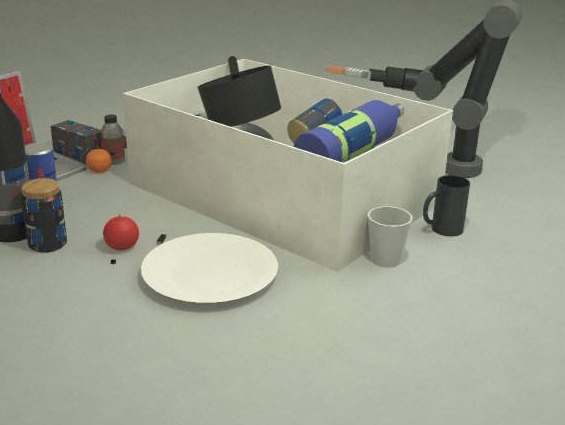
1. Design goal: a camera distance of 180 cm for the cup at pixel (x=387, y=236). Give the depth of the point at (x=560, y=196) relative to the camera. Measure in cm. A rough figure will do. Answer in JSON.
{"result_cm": 176}
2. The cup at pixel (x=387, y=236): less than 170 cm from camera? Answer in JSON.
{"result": true}
